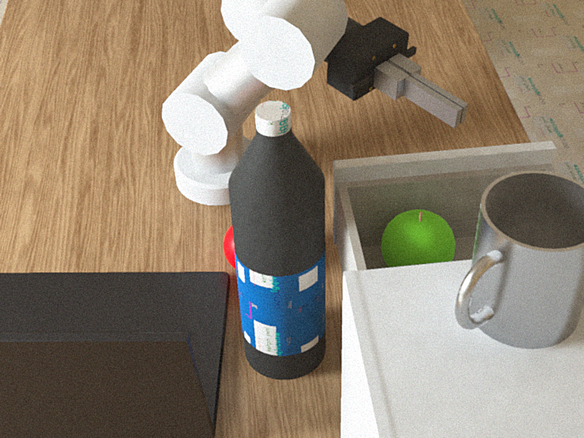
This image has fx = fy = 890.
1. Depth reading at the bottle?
~80.1 cm
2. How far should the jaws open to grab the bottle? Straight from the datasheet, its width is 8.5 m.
About 8.5 cm, going by the photo. Is 8.5 m a typo?
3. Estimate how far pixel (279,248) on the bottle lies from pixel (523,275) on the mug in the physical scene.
~25.9 cm
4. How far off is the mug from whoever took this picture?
~60.3 cm
